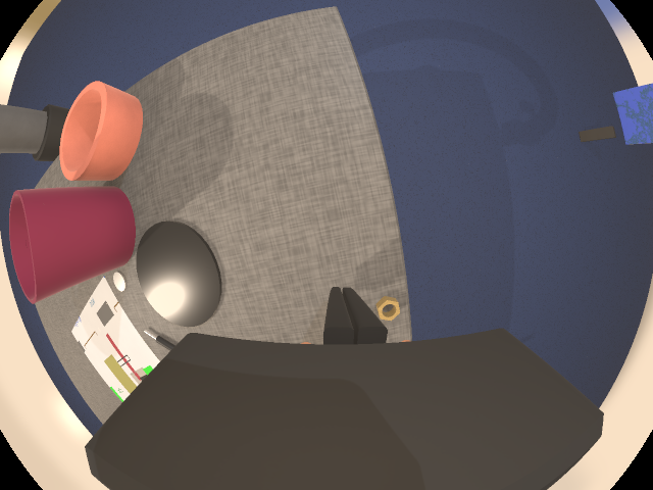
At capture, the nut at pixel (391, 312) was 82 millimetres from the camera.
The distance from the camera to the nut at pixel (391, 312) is 82 millimetres.
